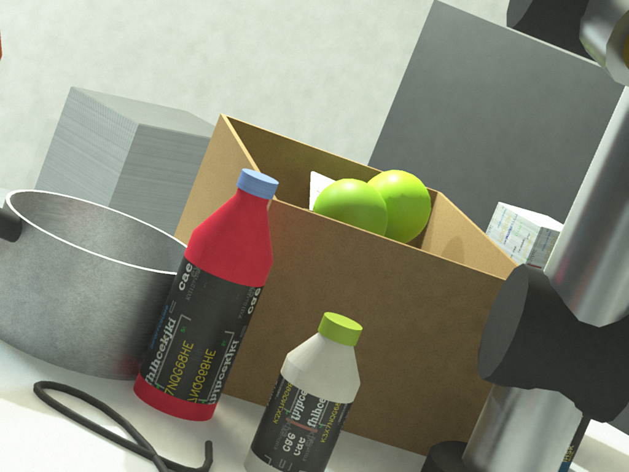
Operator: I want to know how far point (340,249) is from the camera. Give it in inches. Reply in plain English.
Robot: The distance from the camera to point (340,249) is 48.7 inches.
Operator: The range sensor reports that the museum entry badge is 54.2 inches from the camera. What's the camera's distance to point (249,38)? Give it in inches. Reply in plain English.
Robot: The z-distance from the camera to point (249,38) is 189.3 inches.
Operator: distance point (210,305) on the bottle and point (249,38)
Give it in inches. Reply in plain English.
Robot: The Euclidean distance from point (210,305) on the bottle to point (249,38) measures 147.1 inches.
